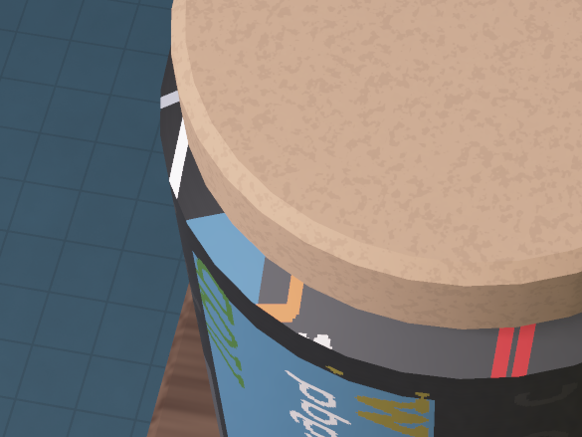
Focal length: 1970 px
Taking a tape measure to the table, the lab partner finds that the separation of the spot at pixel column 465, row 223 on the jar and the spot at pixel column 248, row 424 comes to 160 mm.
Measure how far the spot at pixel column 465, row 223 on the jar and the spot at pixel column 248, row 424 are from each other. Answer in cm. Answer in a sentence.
The spot at pixel column 465, row 223 on the jar and the spot at pixel column 248, row 424 are 16 cm apart.
